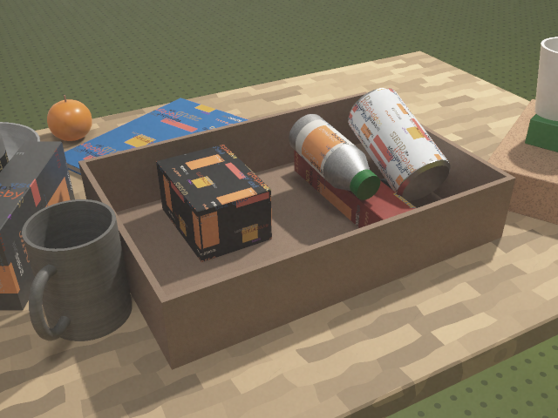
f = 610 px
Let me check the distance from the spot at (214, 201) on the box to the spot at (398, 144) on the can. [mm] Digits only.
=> 209
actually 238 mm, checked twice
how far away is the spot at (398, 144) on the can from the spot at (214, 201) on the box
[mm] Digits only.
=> 238
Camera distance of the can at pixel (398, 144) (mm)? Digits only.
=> 754
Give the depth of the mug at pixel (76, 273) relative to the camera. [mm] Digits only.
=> 575
